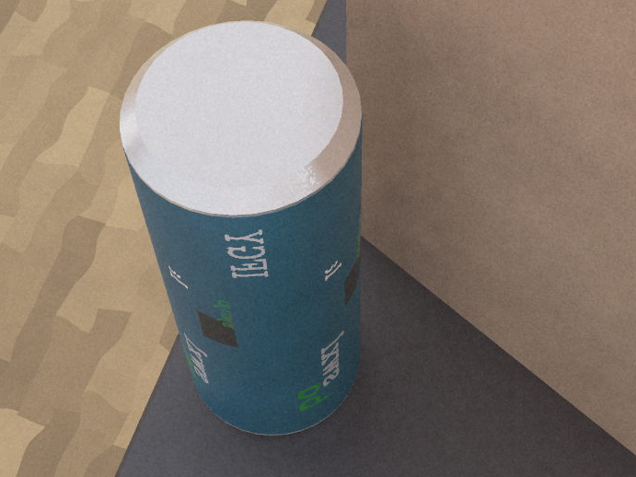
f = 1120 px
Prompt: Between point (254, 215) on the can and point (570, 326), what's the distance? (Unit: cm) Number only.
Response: 12.1

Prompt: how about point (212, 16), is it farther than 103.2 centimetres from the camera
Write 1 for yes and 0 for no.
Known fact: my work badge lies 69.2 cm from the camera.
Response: 1

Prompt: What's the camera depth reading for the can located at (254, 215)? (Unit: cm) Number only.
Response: 23.3

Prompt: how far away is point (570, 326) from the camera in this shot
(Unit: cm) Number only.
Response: 31.5

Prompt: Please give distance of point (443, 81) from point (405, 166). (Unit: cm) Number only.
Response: 4.8

